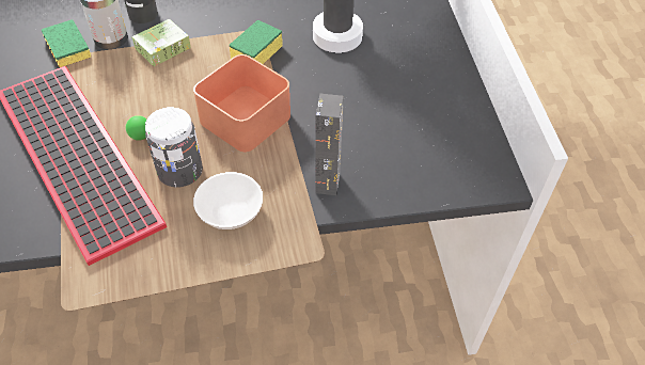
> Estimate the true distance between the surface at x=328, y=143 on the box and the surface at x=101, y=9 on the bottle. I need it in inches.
21.8
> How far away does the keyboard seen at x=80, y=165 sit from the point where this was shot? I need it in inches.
43.7
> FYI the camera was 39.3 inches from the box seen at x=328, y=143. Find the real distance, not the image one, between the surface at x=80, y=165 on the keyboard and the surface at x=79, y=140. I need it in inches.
2.4
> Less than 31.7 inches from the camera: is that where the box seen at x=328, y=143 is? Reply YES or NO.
NO
